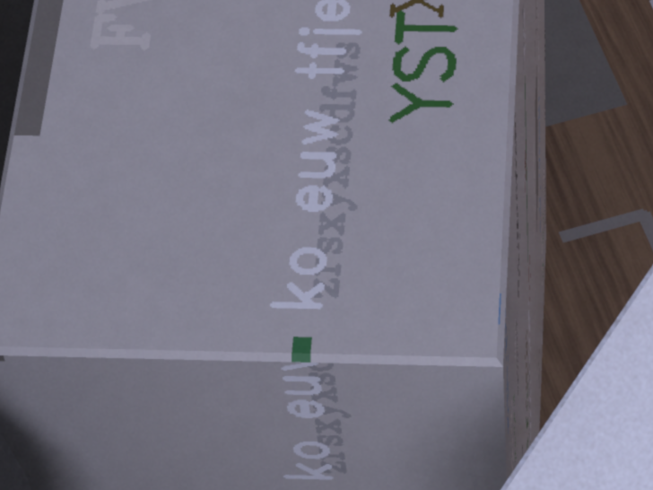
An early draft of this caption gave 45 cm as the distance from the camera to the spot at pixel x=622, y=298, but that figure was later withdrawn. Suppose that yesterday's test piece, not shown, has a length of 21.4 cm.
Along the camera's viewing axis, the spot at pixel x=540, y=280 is 53.1 cm out.
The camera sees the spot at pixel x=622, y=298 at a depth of 56.9 cm.
